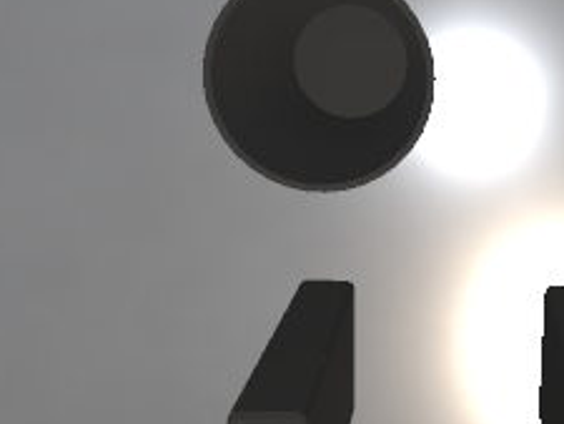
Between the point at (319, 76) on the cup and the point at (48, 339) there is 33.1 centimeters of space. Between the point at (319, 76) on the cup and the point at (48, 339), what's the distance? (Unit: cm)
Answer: 33.1cm
